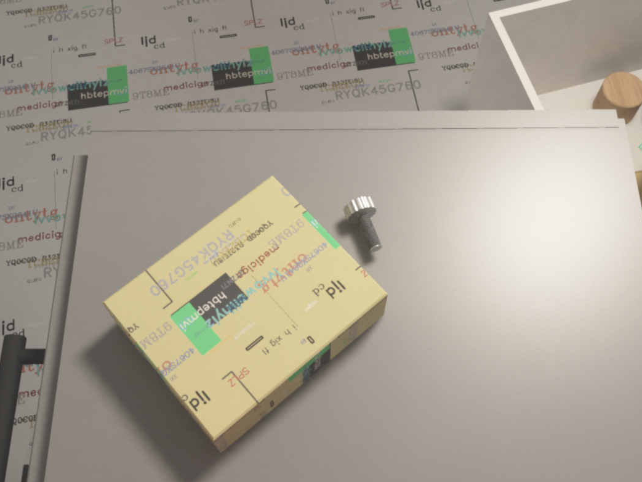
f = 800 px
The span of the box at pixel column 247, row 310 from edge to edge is 9.1 cm.
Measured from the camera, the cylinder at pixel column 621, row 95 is 92.3 cm away.
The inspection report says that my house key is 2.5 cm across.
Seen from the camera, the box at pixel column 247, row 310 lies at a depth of 32.9 cm.
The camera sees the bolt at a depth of 36.6 cm.
